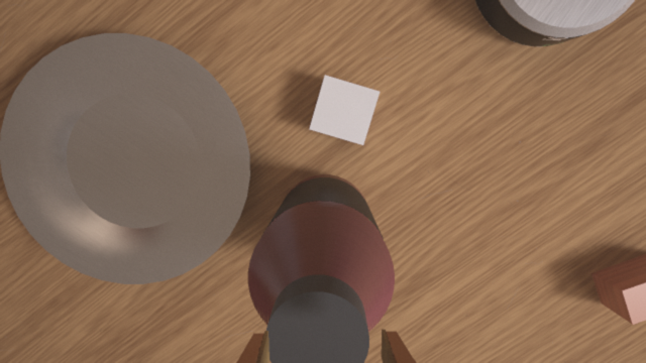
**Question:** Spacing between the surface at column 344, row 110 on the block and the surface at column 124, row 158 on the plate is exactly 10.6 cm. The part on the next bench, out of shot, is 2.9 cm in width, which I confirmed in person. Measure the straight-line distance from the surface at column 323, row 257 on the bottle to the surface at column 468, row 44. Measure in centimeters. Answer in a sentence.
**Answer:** The direct distance between the surface at column 323, row 257 on the bottle and the surface at column 468, row 44 works out to 13.3 cm.

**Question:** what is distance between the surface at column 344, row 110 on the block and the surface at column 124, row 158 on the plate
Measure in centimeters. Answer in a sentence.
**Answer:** The Euclidean distance from the surface at column 344, row 110 on the block to the surface at column 124, row 158 on the plate measures 10.6 cm.

